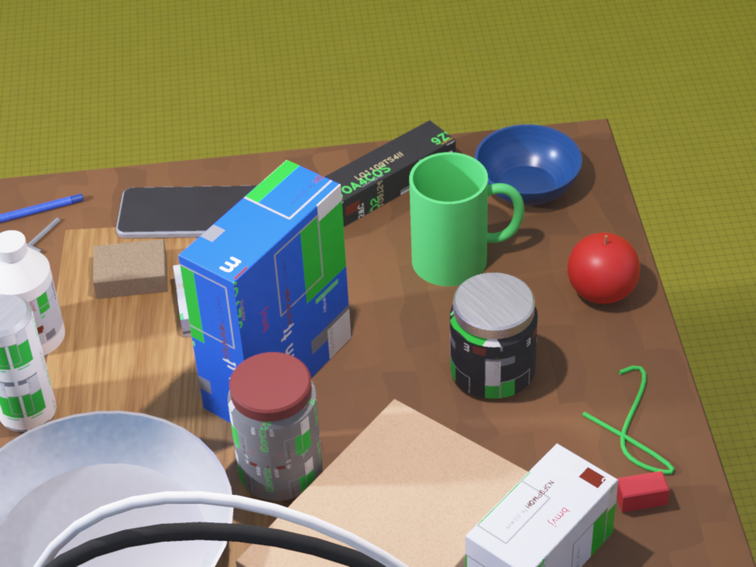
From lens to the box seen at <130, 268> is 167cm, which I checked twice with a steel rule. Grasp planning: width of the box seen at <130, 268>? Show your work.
Depth = 167.0 cm (given)
Endpoints: (93, 272), (166, 265)
Size in pixels = √((166 − 93)² + (272 − 265)²) = 73 px
Focal length ≈ 1690 px
True size = depth × size in pixels ÷ focal length = 167.0 × 73 ÷ 1690 = 7.2 cm
